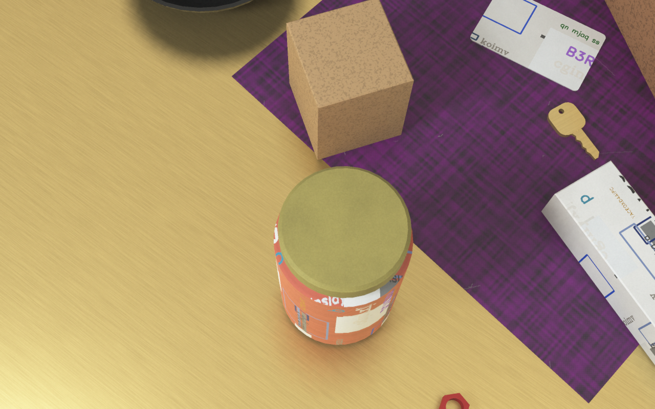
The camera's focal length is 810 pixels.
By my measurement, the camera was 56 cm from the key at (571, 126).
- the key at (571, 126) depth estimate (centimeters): 56
